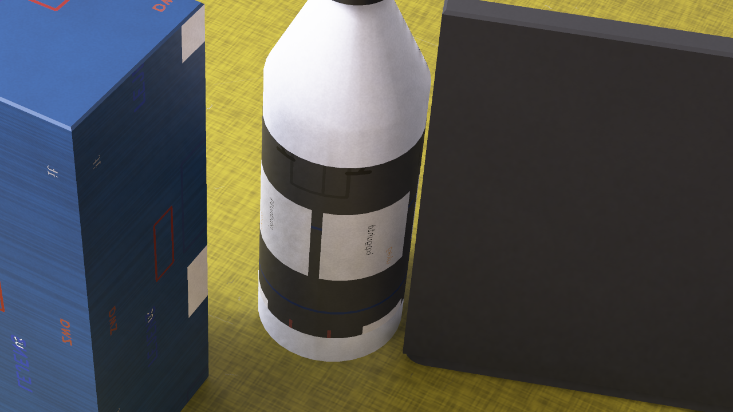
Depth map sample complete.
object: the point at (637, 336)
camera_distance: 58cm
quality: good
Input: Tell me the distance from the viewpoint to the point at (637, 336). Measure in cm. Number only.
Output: 58
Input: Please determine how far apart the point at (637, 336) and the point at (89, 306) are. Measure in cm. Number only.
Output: 21.5
